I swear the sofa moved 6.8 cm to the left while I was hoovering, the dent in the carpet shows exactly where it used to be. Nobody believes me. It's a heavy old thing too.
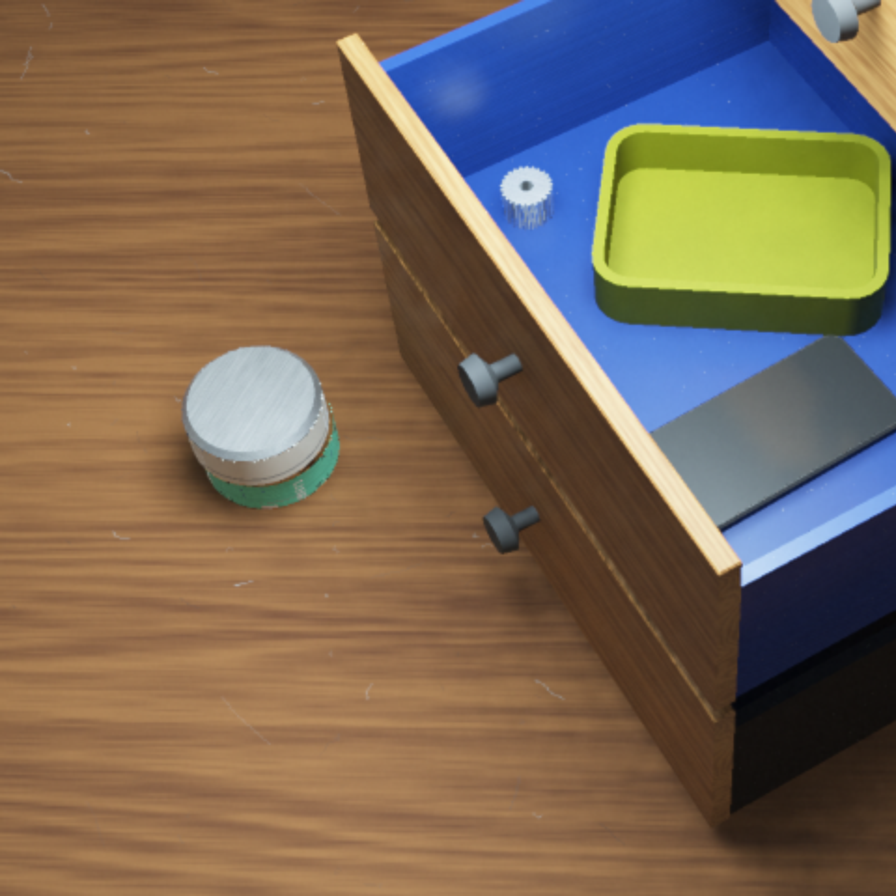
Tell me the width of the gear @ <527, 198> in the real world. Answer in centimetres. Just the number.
2.8
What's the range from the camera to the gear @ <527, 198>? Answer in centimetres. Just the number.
108.9
